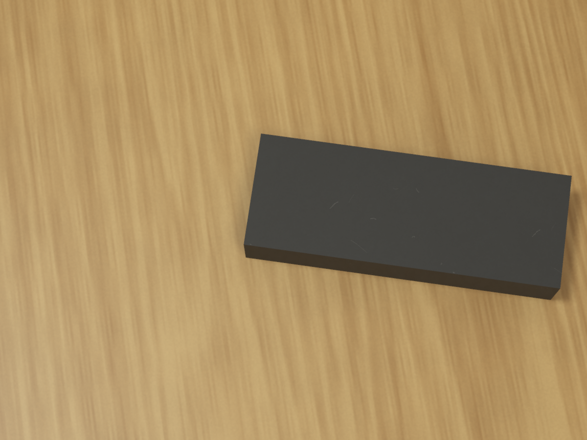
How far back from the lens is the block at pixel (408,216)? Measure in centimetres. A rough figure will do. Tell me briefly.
About 44cm.

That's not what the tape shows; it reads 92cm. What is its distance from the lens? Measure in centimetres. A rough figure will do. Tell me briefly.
92cm, going by the figure you gave.

